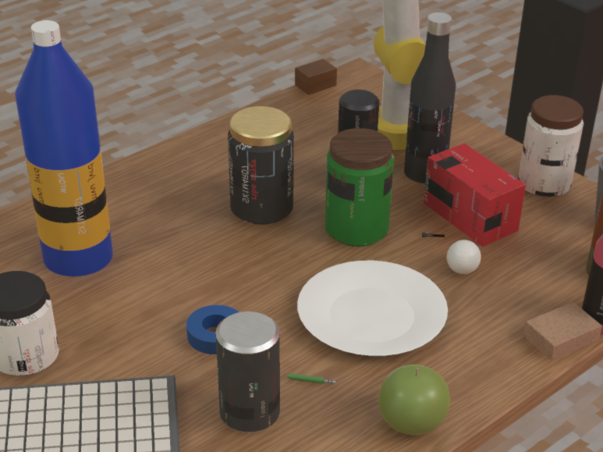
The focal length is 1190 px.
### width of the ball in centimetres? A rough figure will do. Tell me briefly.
The ball measures 4 cm across.

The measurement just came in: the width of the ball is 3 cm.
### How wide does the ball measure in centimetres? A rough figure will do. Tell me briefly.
The ball measures 3 cm across.

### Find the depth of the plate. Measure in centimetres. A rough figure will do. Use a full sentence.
Seen from the camera, the plate lies at a depth of 106 cm.

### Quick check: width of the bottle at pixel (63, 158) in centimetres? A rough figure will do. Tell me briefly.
The bottle at pixel (63, 158) measures 6 cm across.

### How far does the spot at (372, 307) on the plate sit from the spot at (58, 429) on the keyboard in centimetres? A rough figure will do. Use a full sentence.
From the spot at (58, 429) on the keyboard to the spot at (372, 307) on the plate it is 30 cm.

